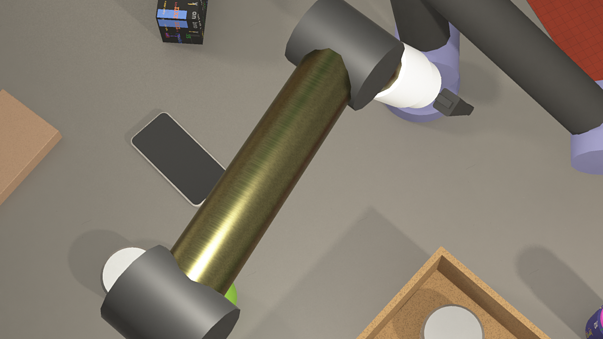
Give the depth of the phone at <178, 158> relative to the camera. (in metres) 1.588 m
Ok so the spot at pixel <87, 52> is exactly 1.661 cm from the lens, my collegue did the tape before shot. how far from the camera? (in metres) I think there's been a mix-up: it looks like 1.661 m, not 1.661 cm.
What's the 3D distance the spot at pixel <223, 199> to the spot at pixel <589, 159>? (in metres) 0.639 m
